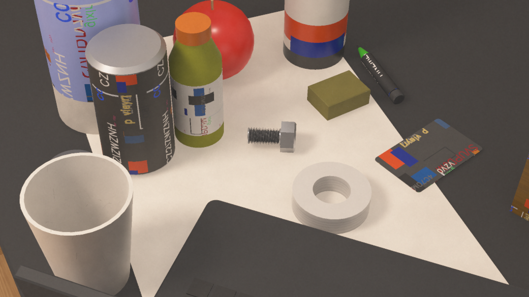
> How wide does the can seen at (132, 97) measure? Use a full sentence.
In reality, the can seen at (132, 97) is 0.064 m wide.
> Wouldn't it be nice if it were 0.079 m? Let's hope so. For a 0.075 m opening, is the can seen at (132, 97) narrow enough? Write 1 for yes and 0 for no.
1
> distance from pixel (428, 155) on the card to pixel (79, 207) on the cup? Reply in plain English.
Straight-line distance, pixel (428, 155) on the card to pixel (79, 207) on the cup: 0.315 m.
